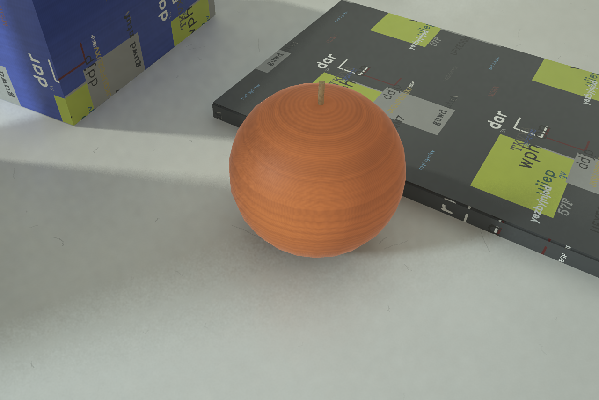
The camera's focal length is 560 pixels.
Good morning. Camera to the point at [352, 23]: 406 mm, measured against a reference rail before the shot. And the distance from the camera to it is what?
The z-distance from the camera to the point at [352, 23] is 406 mm.
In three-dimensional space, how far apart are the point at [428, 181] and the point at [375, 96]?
The segment joining the point at [428, 181] and the point at [375, 96] has a length of 77 mm.
